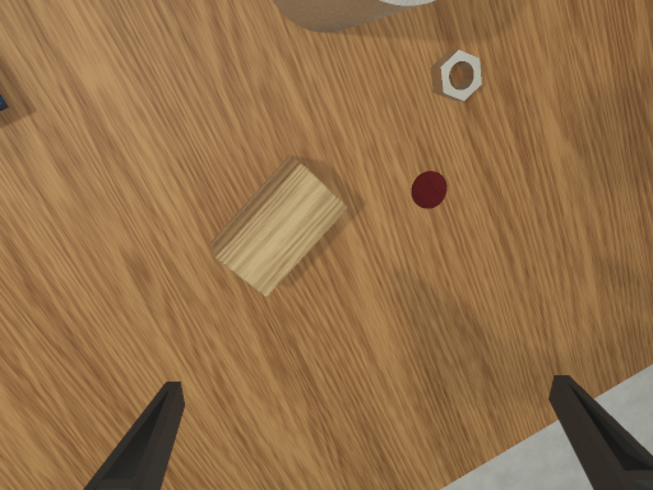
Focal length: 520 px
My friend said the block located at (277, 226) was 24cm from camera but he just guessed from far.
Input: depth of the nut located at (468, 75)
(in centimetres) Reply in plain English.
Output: It's roughly 32cm from the lens.
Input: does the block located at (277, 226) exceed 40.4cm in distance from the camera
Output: no
